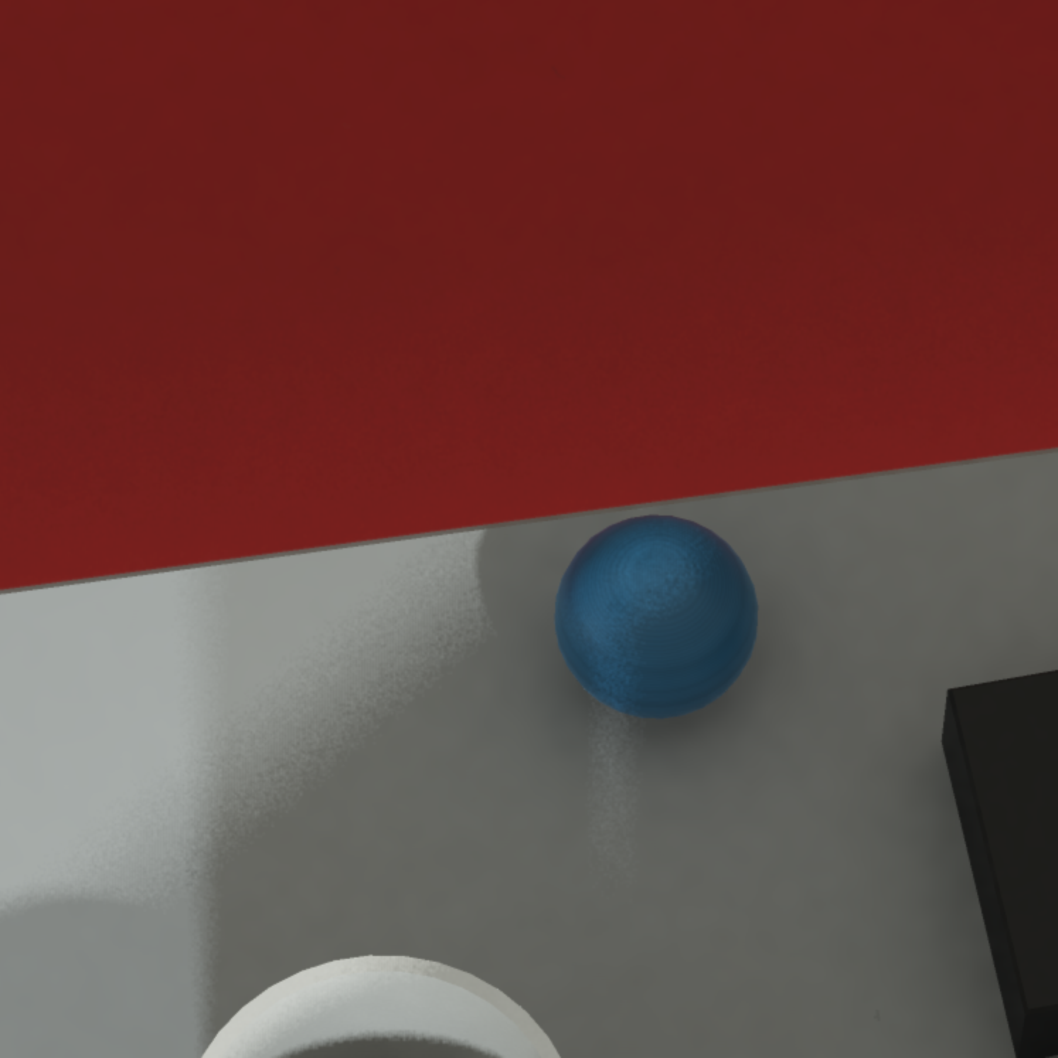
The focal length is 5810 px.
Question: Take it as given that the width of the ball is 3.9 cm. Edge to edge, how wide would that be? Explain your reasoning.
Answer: Real span = 3.9 cm, as given
There's nothing to calculate: the width is 3.9 cm.
